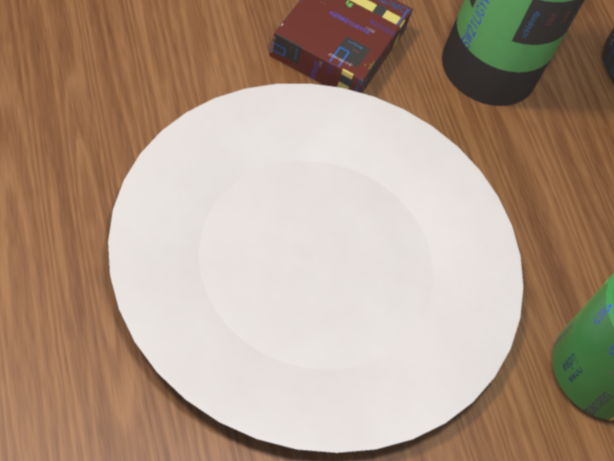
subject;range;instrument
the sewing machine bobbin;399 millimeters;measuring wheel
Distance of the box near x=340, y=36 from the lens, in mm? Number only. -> 746
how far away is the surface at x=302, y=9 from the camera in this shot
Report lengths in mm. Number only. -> 753
